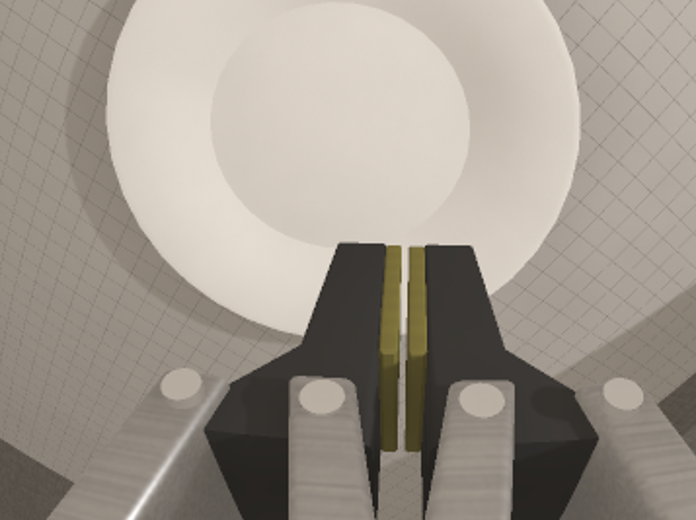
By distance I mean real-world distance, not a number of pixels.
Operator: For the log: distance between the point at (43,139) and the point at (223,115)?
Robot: 9.1 centimetres.
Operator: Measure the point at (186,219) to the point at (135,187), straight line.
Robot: 2.4 centimetres.
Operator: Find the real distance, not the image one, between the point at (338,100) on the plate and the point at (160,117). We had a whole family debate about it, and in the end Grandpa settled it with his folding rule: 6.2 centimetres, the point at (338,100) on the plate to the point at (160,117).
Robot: 6.2 centimetres.
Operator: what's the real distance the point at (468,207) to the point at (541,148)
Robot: 3.4 centimetres.
